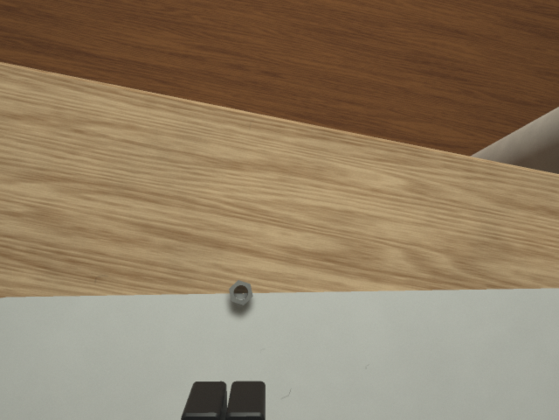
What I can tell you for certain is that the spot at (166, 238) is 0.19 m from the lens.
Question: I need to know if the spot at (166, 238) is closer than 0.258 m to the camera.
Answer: yes

